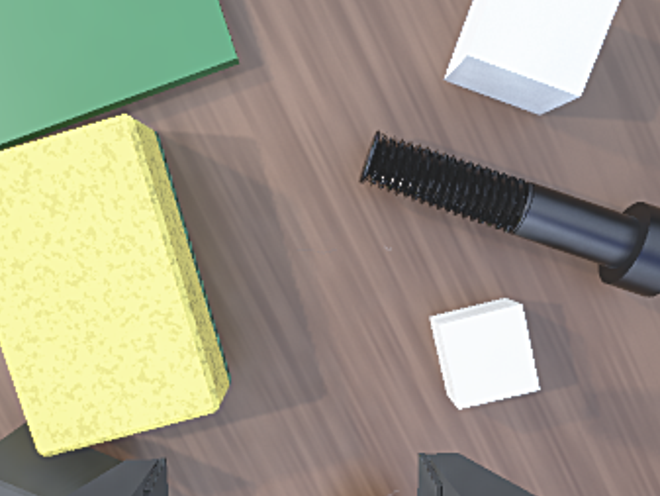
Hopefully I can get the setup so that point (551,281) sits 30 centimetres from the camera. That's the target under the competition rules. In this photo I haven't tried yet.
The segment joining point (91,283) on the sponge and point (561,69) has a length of 16.7 centimetres.
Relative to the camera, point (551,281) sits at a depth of 26.7 centimetres.
